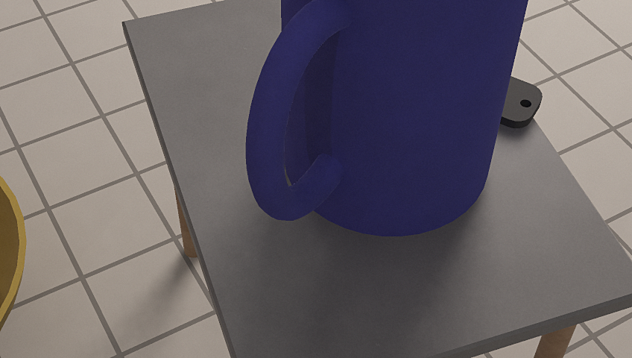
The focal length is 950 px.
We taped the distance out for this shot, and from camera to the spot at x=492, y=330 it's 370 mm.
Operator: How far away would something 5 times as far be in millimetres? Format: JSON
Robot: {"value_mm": 1850}
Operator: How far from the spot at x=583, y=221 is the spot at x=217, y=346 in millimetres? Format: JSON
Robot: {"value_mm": 250}
